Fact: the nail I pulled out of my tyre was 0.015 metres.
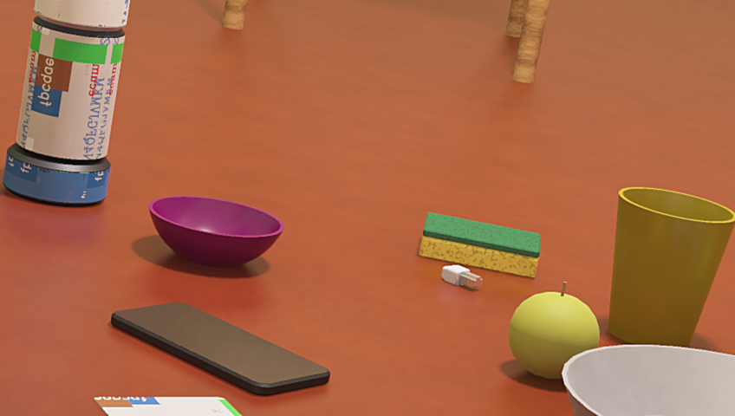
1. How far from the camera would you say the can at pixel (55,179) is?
roughly 1.63 metres
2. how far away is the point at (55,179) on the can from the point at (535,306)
roughly 0.43 metres
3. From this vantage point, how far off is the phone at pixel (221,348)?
roughly 1.34 metres
